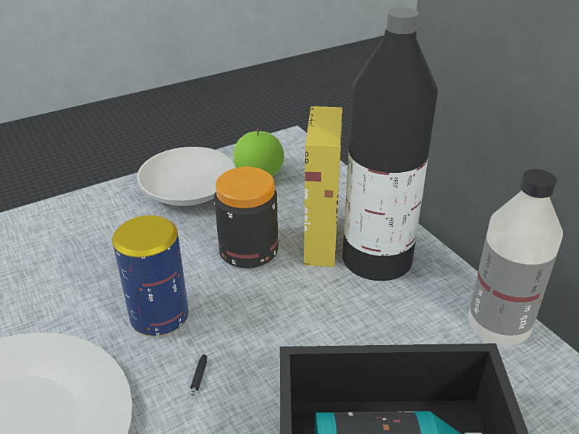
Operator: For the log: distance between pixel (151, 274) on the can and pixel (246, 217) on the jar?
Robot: 140 mm
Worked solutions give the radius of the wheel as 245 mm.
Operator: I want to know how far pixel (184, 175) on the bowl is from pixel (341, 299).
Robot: 337 mm
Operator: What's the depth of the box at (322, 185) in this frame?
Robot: 714 mm
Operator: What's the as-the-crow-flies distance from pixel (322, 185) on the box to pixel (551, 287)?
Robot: 510 mm
